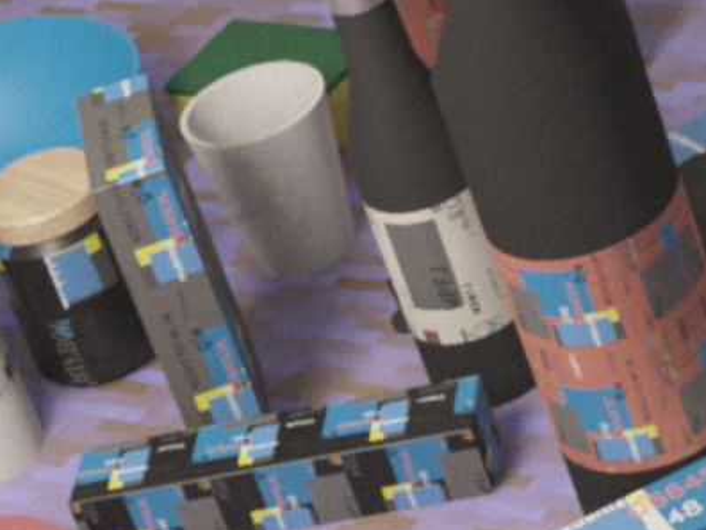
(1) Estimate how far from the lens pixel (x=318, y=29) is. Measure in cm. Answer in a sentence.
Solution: The depth of pixel (x=318, y=29) is 227 centimetres.
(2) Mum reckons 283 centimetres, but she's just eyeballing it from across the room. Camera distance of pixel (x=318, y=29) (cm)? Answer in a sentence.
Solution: The z-distance from the camera to pixel (x=318, y=29) is 227 centimetres.
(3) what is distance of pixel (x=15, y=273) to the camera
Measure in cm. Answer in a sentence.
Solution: In camera coordinates, pixel (x=15, y=273) has a depth of 208 centimetres.
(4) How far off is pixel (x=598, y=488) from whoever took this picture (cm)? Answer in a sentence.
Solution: Pixel (x=598, y=488) sits 187 centimetres from the camera.
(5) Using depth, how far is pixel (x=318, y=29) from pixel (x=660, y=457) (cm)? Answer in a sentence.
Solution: Taking depth into account, pixel (x=318, y=29) and pixel (x=660, y=457) are 50 centimetres apart.
